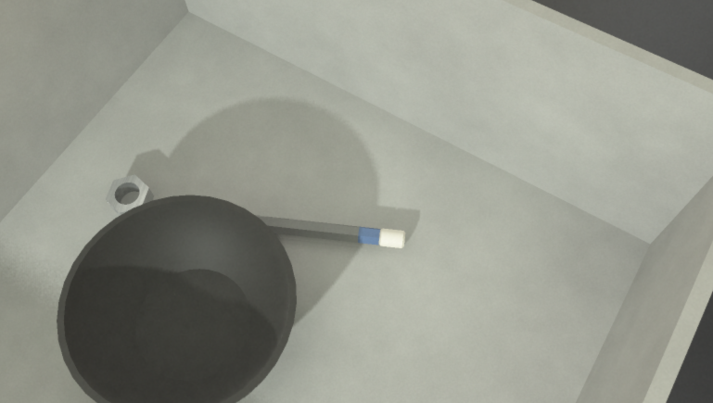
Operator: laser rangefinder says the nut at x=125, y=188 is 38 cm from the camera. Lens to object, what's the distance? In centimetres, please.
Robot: 38 cm
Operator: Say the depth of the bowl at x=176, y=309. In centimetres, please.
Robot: approx. 35.2 cm
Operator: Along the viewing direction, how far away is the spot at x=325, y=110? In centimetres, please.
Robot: approx. 40.5 cm
